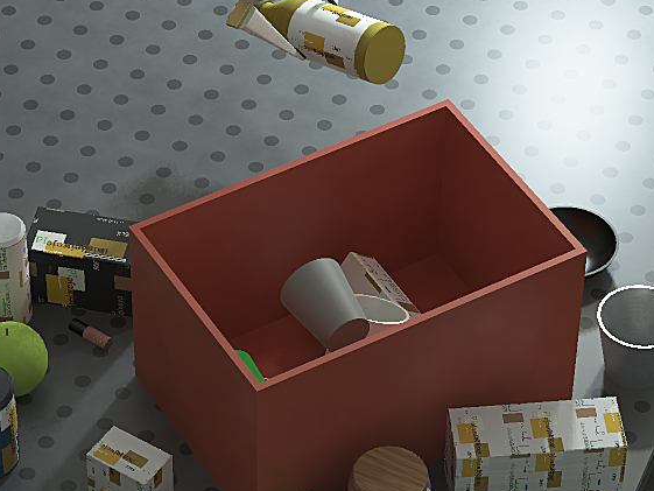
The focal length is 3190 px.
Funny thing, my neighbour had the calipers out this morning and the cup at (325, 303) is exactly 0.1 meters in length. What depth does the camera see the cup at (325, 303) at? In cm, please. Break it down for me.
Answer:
Real size ≈ 10.0 cm (your figure)
Edge pixels: (302, 267), (343, 347)
Size in pixels = √((343 - 302)² + (347 - 267)²) = 90 px
Depth = focal length × real size / size in pixels = 3190 × 10.0 / 90 = 354.4 cm
